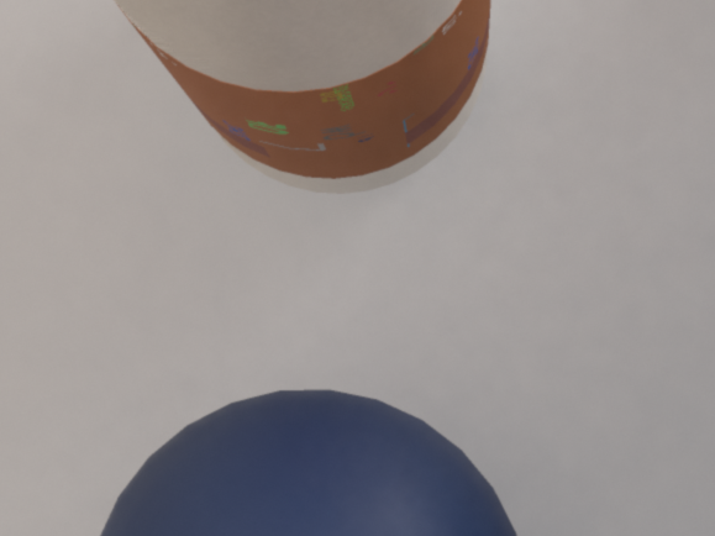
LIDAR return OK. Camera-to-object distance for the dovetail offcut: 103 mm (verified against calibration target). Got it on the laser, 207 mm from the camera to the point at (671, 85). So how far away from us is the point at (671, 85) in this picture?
207 mm
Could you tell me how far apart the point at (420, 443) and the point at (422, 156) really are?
41 mm
